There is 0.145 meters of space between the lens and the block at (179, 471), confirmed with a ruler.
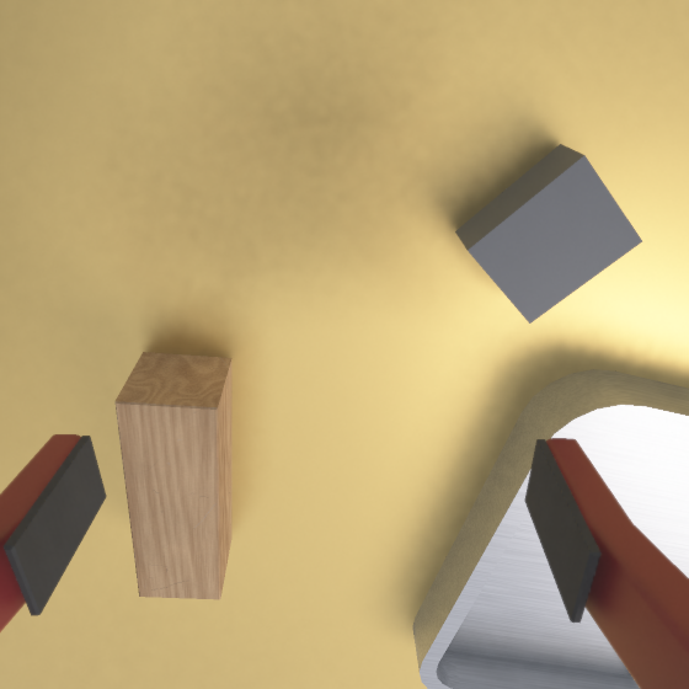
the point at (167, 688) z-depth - 0.235 meters
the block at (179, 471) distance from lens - 0.145 meters
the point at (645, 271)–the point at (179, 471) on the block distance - 0.135 meters
